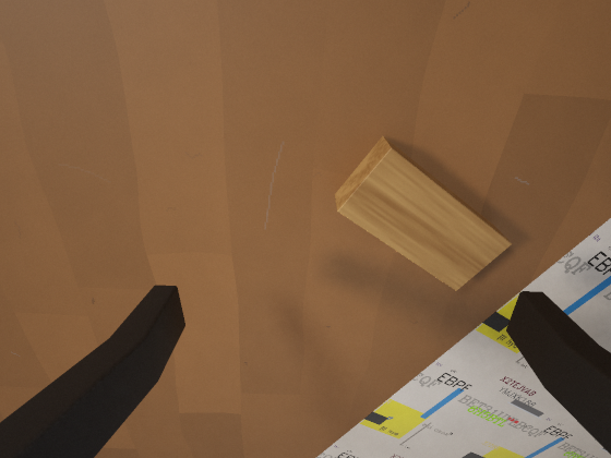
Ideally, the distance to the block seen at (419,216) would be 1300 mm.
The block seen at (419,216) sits 131 mm from the camera.
